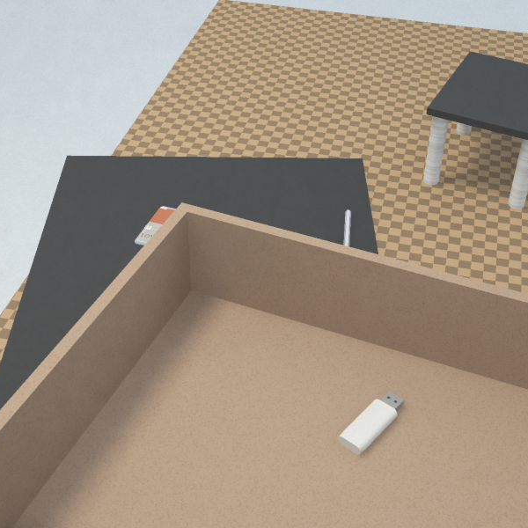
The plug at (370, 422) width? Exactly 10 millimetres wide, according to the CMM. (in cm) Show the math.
Real span ≈ 1.0 cm (from the question)
Answer: 1.0 cm
